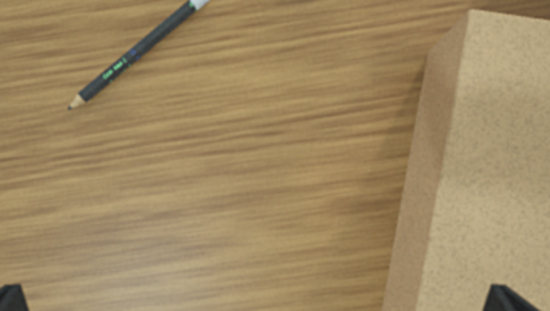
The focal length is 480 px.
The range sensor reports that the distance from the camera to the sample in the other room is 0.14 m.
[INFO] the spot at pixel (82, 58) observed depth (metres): 0.286
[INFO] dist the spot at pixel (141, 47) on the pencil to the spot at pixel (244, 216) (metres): 0.112
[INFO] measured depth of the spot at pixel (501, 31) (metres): 0.197
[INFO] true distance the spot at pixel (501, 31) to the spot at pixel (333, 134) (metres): 0.104
